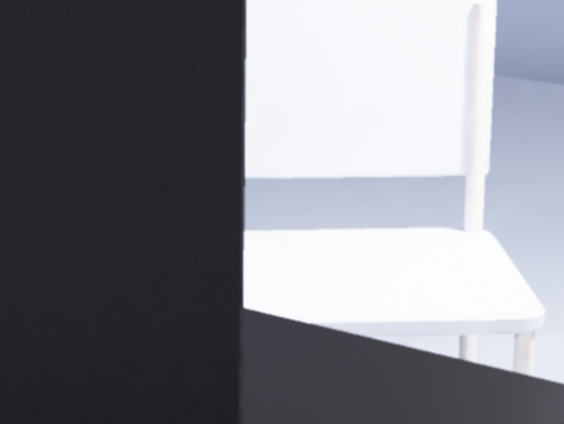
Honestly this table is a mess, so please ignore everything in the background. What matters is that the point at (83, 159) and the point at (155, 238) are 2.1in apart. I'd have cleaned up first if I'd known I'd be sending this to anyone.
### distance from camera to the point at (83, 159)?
The point at (83, 159) sits 40.9in from the camera.

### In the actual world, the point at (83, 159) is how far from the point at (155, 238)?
The straight-line distance between the point at (83, 159) and the point at (155, 238) is 2.1in.

